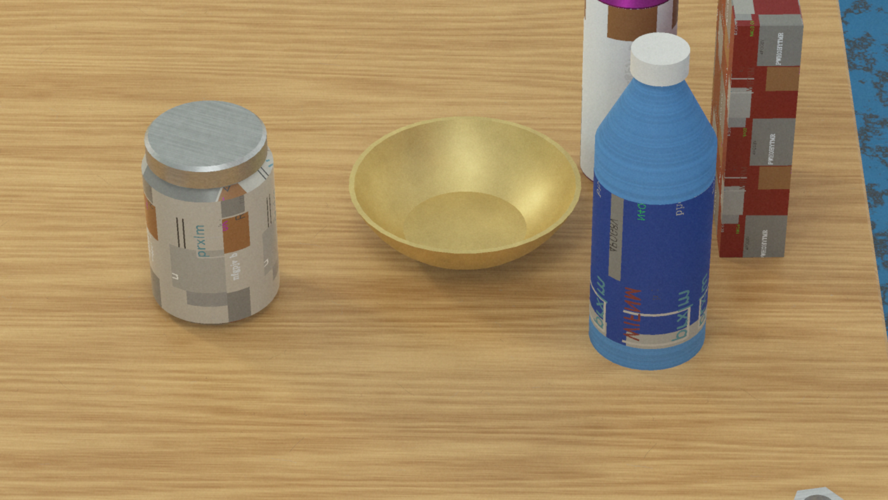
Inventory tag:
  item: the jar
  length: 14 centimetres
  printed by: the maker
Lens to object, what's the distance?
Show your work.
Real span = 14.0 cm, as given
Edges: (201, 101), (221, 324)
Apparent span = √((221 − 201)² + (324 − 101)²) = 224 px
Focal length ≈ 2840 px
Distance = focal length × real span ÷ apparent span = 2840 × 14.0 ÷ 224 = 177.5 cm
